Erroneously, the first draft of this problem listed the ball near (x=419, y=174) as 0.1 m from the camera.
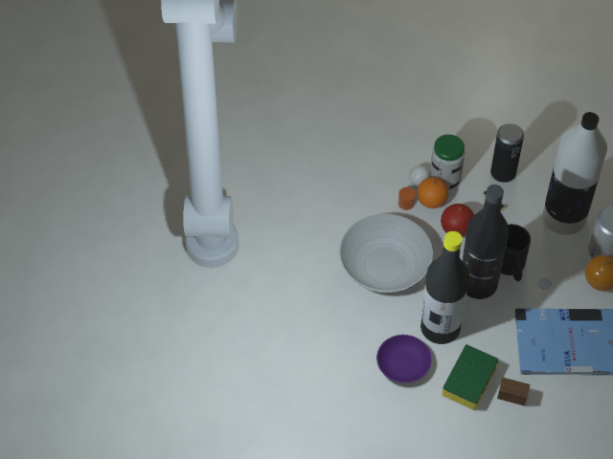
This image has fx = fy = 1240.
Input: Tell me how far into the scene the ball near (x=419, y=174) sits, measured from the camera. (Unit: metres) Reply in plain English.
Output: Roughly 2.51 m.
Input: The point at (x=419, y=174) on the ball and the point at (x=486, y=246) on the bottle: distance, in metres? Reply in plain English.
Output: About 0.32 m, straight-line.
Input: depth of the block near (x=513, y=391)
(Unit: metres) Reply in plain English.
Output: Depth: 2.24 m.
